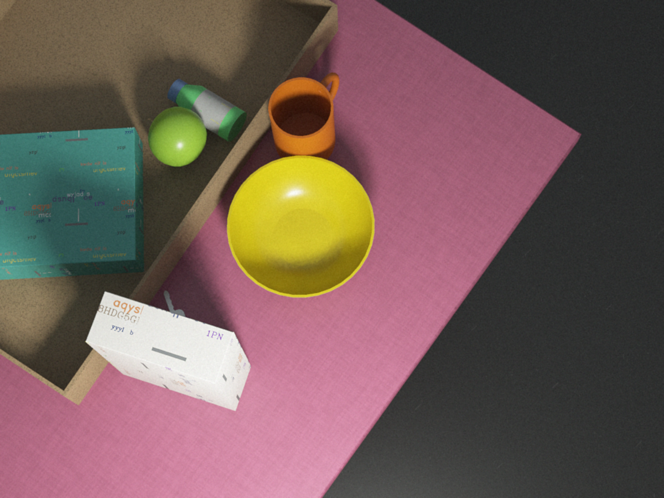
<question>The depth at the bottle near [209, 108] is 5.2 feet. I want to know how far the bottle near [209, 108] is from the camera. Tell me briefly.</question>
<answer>5.2 feet.</answer>
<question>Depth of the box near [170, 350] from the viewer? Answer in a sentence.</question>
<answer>It's 4.4 feet away.</answer>
